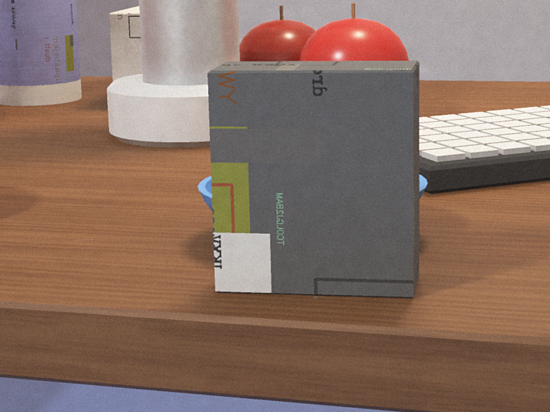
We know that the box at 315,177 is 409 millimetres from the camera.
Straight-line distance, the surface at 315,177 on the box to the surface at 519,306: 76 millimetres.
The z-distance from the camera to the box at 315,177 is 409 millimetres.
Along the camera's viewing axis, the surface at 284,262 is 417 millimetres out.
